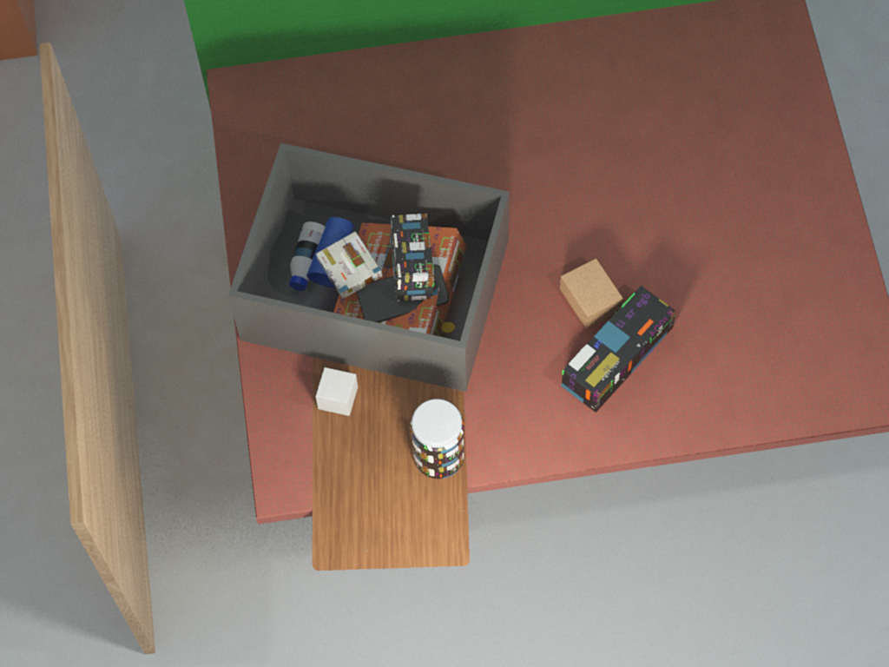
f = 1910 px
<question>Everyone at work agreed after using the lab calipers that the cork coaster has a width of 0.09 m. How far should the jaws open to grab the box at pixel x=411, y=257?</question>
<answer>approx. 0.06 m</answer>
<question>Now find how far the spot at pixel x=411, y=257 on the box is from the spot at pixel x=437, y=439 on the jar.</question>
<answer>approx. 0.31 m</answer>
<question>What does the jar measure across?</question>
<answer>approx. 0.08 m</answer>
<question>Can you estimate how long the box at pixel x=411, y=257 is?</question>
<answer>approx. 0.14 m</answer>
